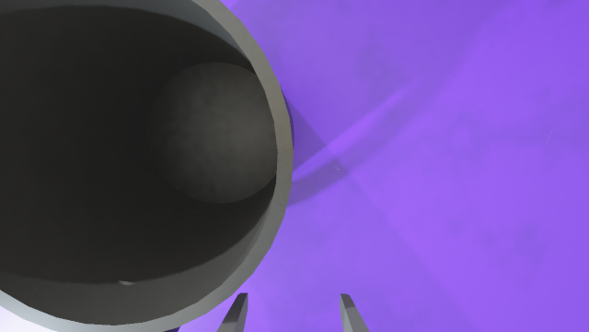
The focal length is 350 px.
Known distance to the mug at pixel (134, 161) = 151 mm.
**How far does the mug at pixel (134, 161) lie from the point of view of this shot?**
151 mm.

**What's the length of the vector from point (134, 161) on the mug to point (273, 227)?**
106 mm.

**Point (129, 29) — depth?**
99 mm.

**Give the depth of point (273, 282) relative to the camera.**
182 mm.

